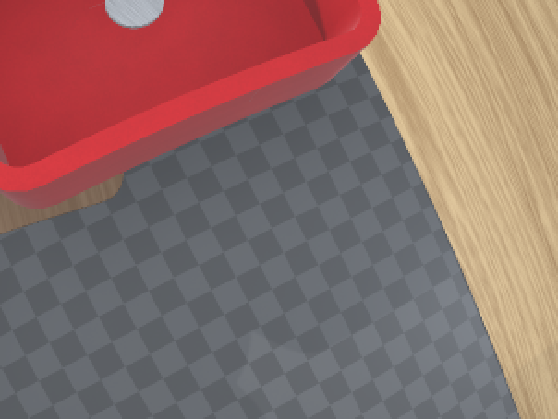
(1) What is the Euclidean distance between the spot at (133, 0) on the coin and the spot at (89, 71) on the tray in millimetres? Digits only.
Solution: 28
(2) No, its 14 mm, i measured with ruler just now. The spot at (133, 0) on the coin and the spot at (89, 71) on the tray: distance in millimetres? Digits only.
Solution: 14
